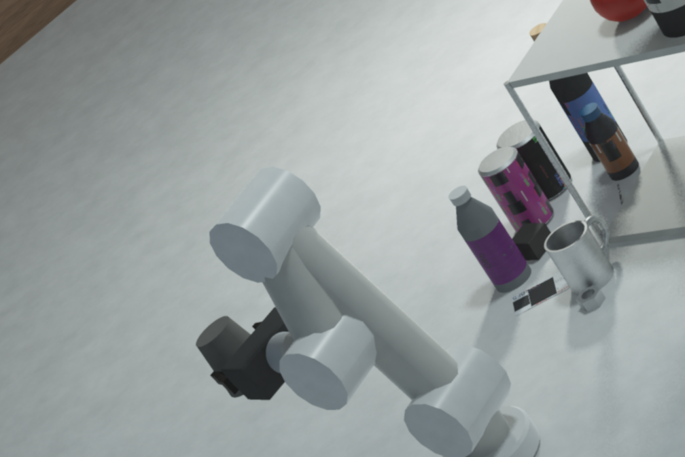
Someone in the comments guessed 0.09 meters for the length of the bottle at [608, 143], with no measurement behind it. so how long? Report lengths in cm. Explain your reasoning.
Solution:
Distance from the camera ≈ 293.3 cm
Edges: (585, 105), (628, 176)
Size in pixels = √((628 - 585)² + (176 - 105)²) = 83 px
Focal length ≈ 2000 px
Actual size = distance from the camera · size in pixels / focal length = 293.3 · 83 / 2000 = 12.2 cm
